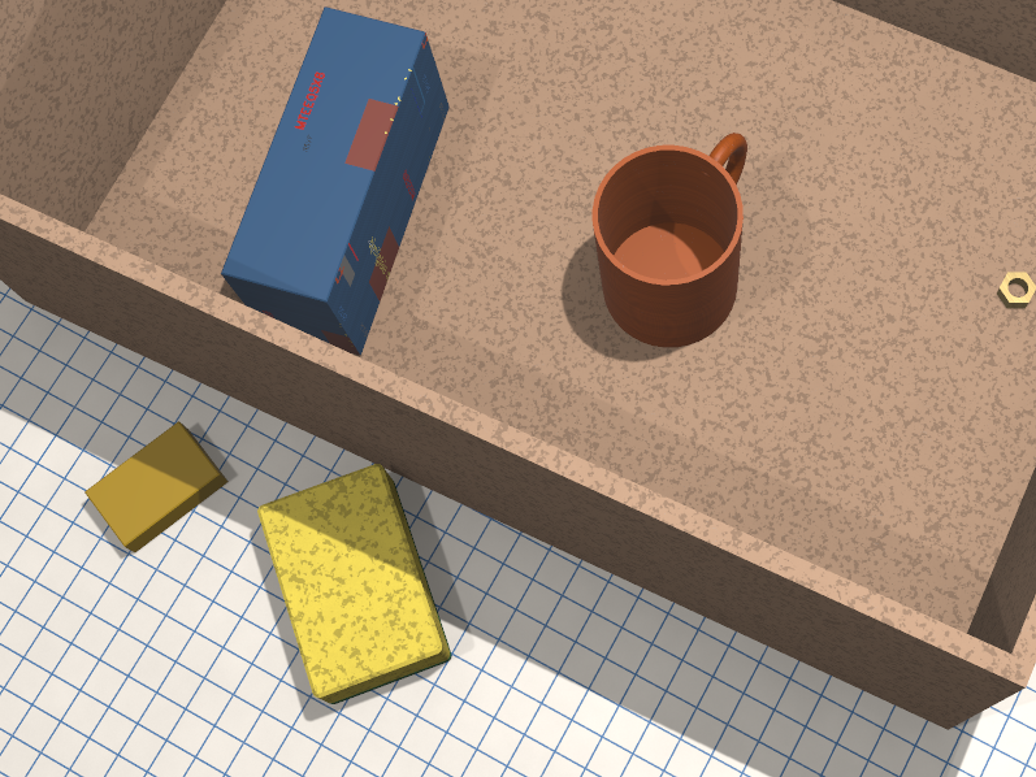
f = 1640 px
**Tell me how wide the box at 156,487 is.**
Just about 4.5 cm.

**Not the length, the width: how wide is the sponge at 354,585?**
About 7.6 cm.

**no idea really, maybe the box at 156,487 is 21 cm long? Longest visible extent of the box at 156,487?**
I make the box at 156,487 about 6.7 cm.

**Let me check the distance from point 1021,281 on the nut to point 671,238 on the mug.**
Somewhere around 21 cm.

